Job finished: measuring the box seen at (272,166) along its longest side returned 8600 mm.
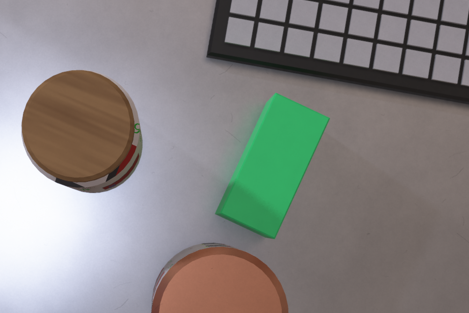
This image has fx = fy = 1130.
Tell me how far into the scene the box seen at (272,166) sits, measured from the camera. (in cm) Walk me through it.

8600 mm can't be right, so I'll go by the picture.
Actual span ≈ 7.9 cm
Edge pixels: (244, 227), (301, 104)
Span in the image = √((301 − 244)² + (227 − 104)²) = 136 px
Distance = focal length × actual span / span in the image = 1130 × 7.9 / 136 = 65.6 cm
